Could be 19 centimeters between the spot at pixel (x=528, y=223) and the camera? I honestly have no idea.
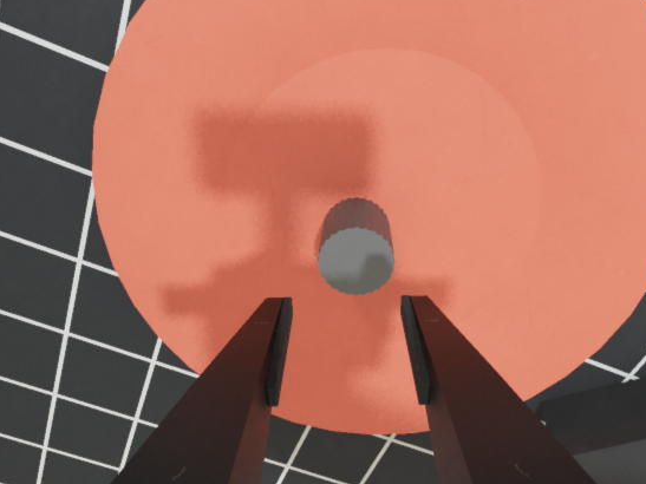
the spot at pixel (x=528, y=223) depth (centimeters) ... 19.4
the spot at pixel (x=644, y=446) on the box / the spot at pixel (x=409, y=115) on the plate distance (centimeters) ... 18.1
